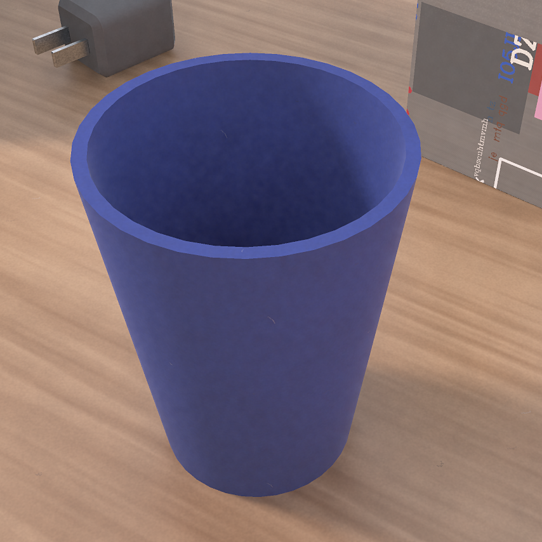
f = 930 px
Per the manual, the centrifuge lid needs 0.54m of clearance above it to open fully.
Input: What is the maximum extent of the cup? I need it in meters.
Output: 0.097m
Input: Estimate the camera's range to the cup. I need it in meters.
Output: 0.17m
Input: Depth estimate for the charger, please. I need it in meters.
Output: 0.346m
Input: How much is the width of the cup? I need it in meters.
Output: 0.061m
